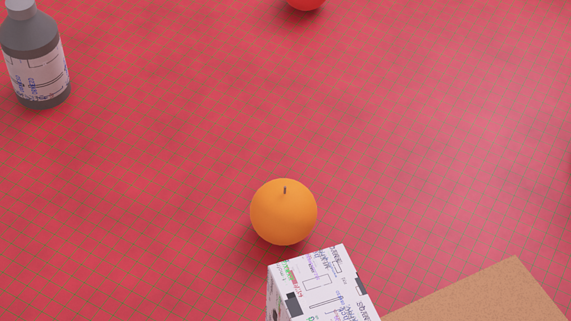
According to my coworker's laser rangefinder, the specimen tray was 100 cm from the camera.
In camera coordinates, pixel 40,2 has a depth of 105.8 cm.
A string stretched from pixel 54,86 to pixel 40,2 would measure 18.8 cm.
